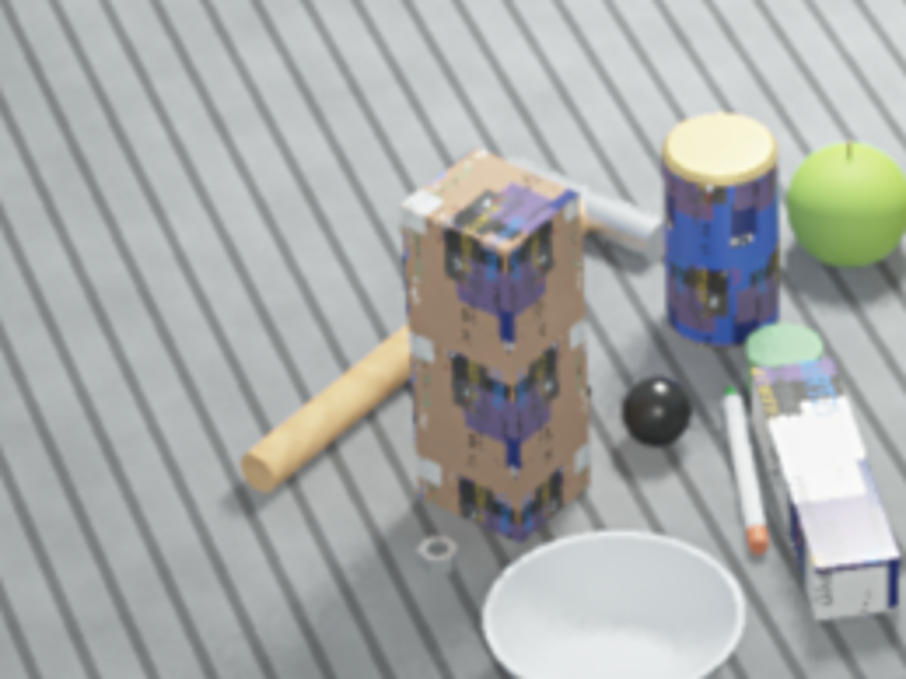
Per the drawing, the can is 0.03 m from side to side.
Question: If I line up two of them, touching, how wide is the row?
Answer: That comes to 0.06 m.

